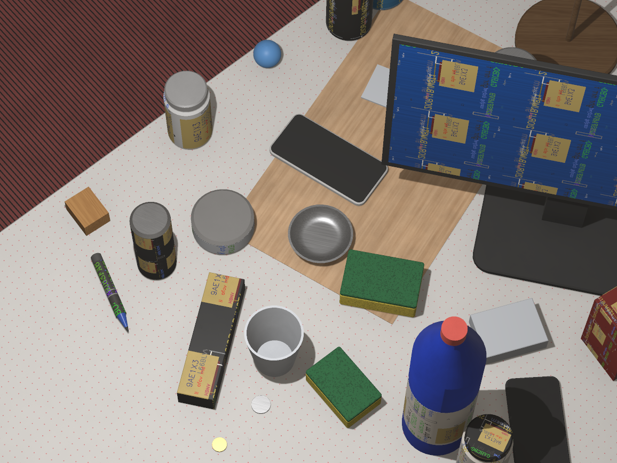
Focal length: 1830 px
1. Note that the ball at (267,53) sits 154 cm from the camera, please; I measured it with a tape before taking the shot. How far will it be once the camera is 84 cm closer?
70 cm
